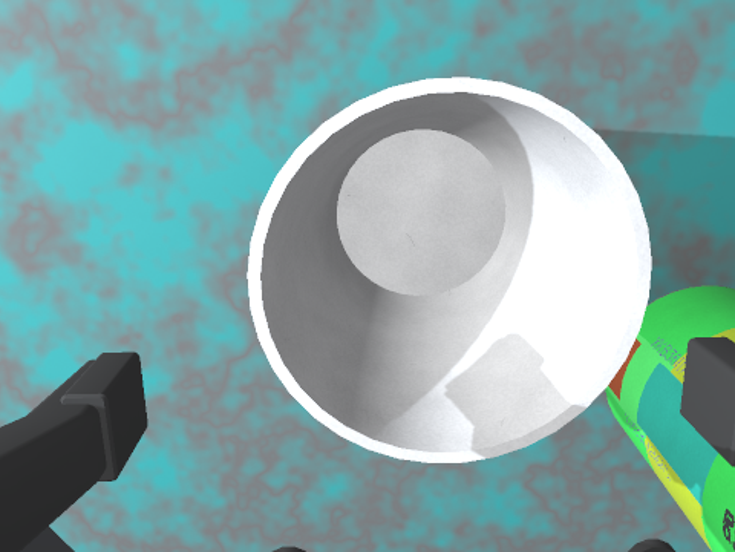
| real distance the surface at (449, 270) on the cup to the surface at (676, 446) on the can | 9 cm |
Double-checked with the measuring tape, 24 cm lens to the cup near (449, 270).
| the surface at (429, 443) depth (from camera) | 17 cm |
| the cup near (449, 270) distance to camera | 24 cm |
